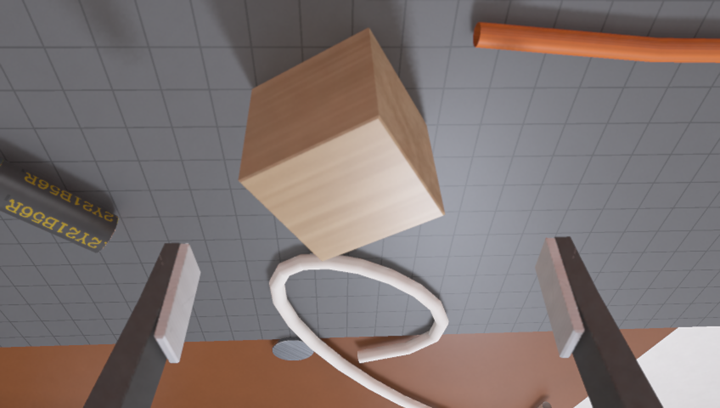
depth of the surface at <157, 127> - 6 in
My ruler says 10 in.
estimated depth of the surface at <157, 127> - 10 in
